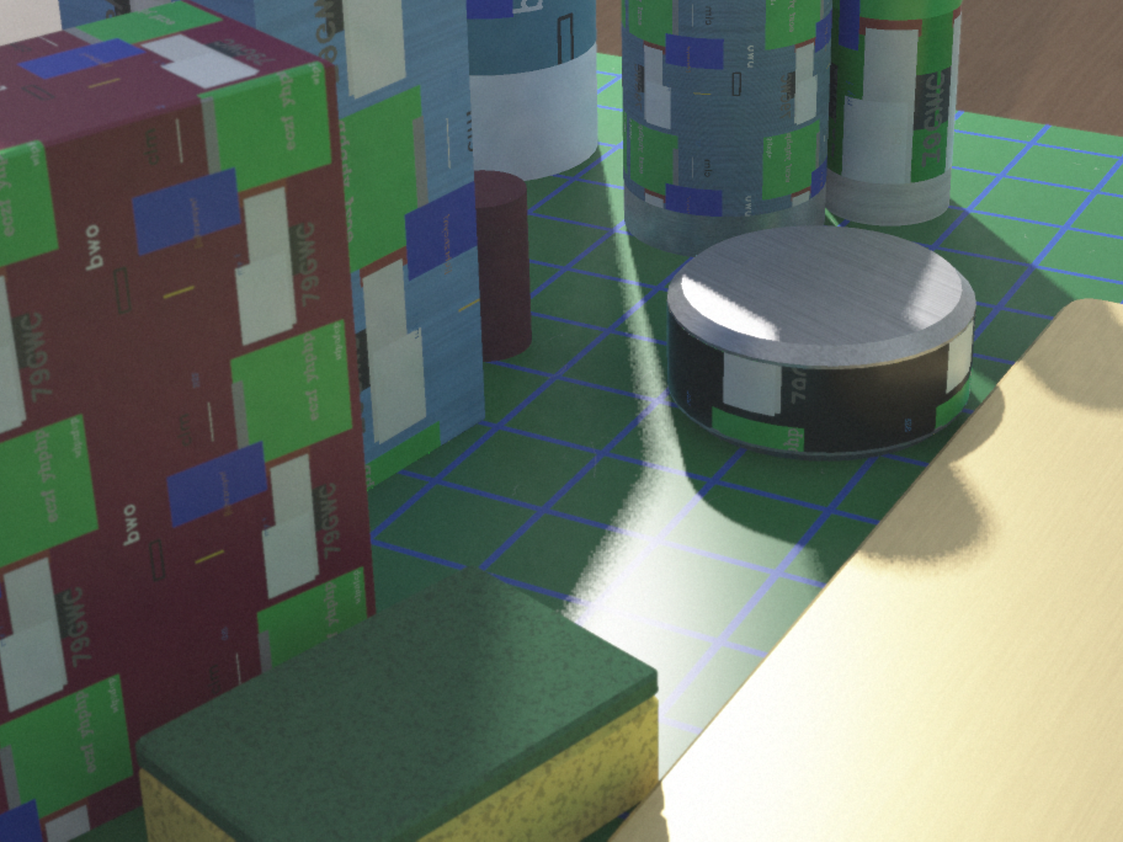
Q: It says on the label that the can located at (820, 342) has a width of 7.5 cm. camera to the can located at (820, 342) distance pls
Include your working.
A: True size = 7.5 cm (your figure)
Opposite edges: (668, 343), (973, 343)
Apparent size = 973 - 668 = 305 px
Focal length ≈ 2190 px
Distance from the camera = focal length · true size / apparent size = 2190 · 7.5 / 305 = 53.9 cm
